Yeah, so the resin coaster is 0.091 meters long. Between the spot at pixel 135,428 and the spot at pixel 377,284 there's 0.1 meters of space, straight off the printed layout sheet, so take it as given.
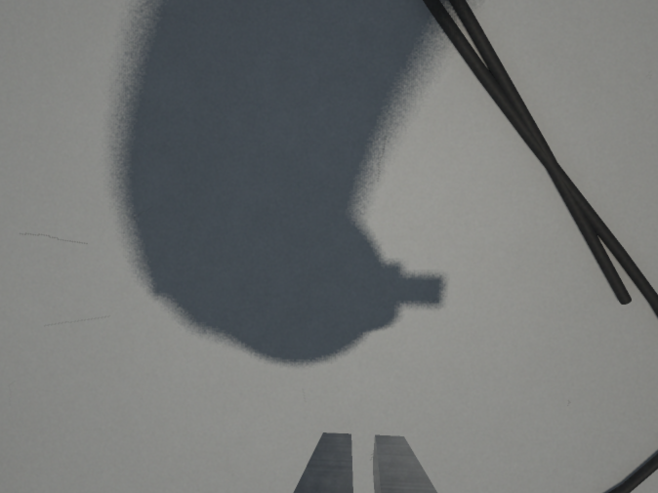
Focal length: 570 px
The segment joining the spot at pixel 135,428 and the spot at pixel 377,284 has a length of 0.1 meters.
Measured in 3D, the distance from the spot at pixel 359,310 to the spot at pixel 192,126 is 0.08 meters.
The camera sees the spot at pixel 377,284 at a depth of 0.18 meters.
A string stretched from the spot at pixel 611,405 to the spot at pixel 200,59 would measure 0.17 meters.
